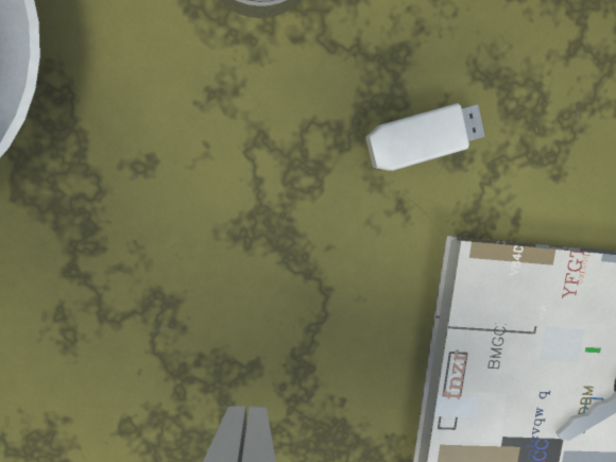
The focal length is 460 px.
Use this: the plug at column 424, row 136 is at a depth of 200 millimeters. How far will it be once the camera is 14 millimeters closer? That comes to 186 millimeters.
